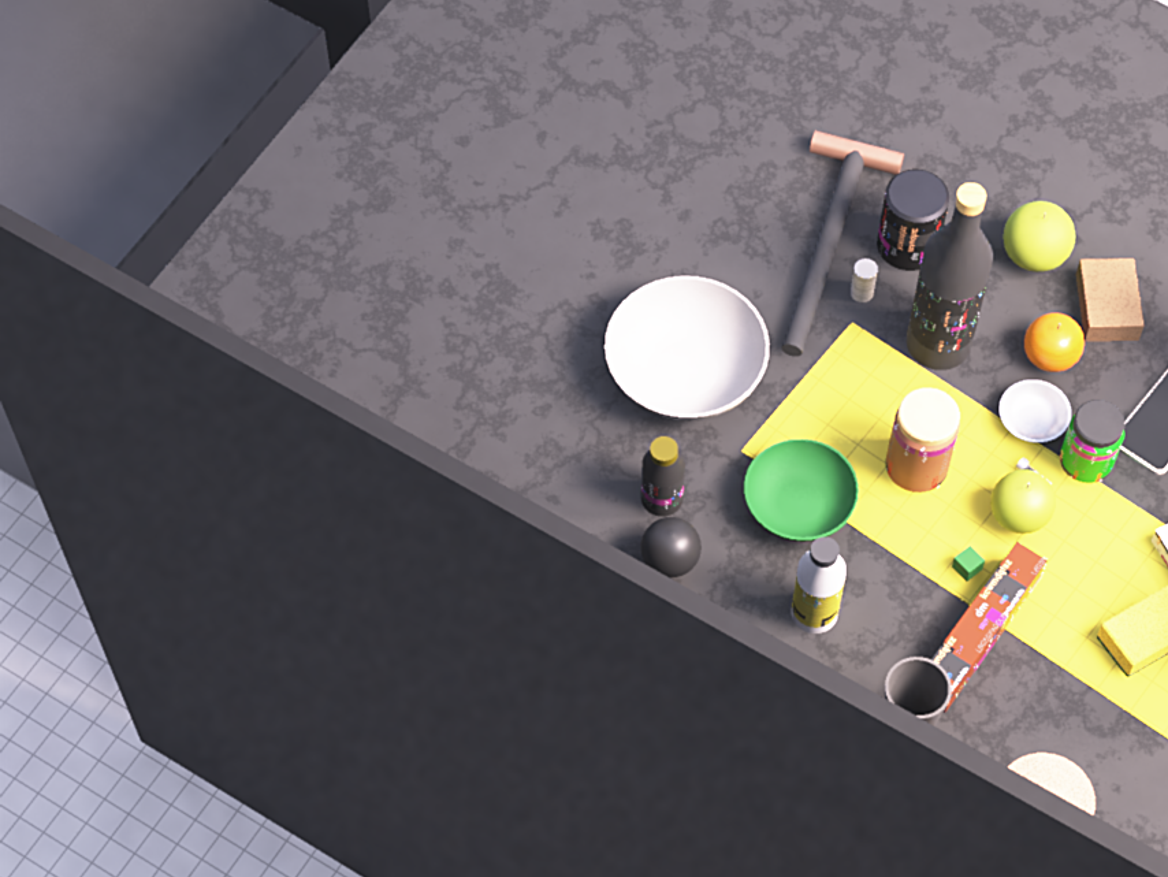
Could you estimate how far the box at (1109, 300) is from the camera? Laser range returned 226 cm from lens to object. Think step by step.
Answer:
Depth = 226.0 cm (your figure)
No estimate is needed, so the answer is 226.0 cm.
